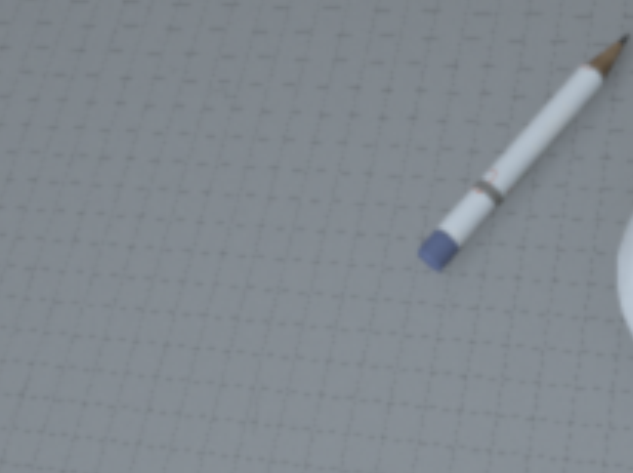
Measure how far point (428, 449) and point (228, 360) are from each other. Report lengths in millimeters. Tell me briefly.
About 74 mm apart.
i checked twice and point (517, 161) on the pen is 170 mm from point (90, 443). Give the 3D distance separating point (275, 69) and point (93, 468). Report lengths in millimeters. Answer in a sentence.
I get 159 mm.
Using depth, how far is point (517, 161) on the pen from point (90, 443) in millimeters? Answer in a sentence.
I get 170 mm.
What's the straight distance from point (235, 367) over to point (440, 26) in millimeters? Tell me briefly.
147 mm
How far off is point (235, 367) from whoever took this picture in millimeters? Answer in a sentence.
It's 330 mm away.
